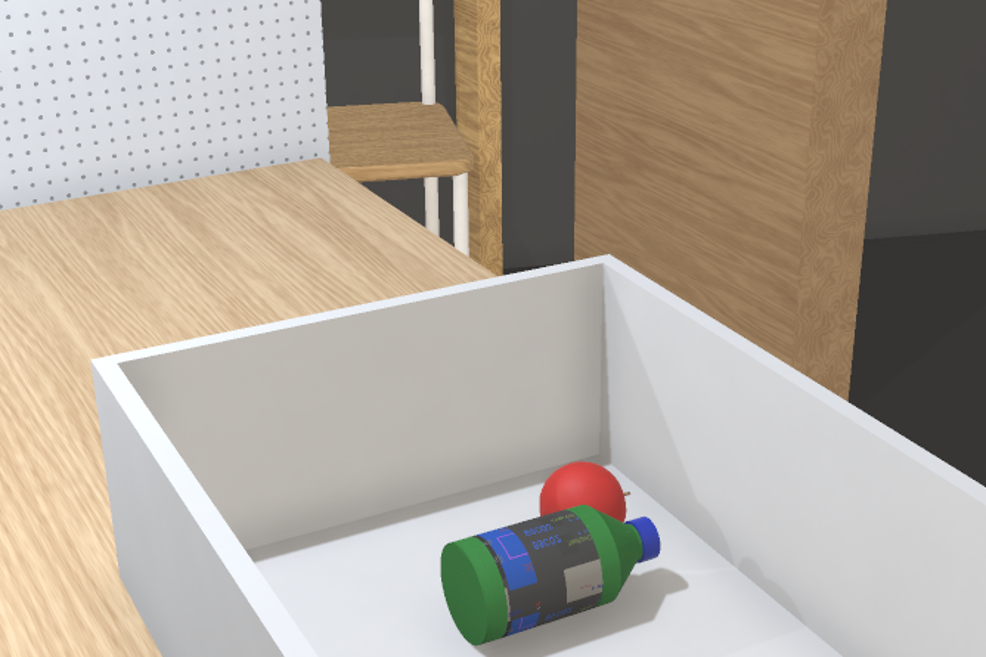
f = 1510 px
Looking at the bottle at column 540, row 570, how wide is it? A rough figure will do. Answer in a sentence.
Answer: In reality, the bottle at column 540, row 570 is 7 centimetres wide.
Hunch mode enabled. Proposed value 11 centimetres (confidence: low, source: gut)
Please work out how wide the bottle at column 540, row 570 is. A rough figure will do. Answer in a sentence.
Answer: The width of the bottle at column 540, row 570 is 7 centimetres.
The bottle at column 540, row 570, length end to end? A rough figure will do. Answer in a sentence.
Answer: The true length of the bottle at column 540, row 570, not its pixel size, is 15 centimetres.
